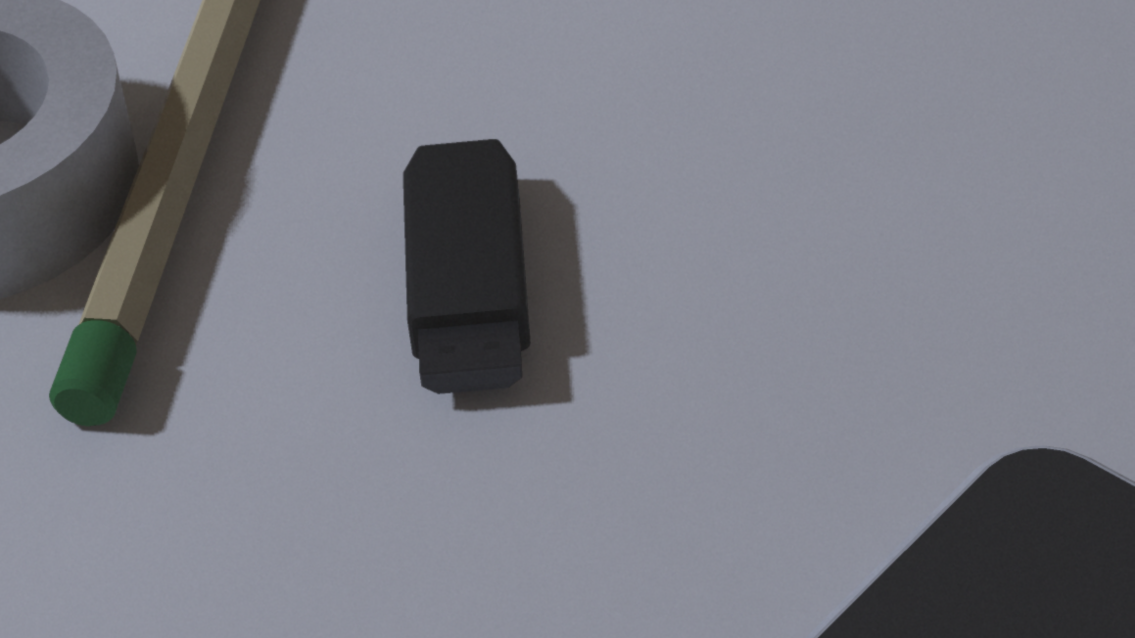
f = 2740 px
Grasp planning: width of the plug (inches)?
0.7 inches
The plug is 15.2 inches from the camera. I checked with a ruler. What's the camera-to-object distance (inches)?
15.2 inches
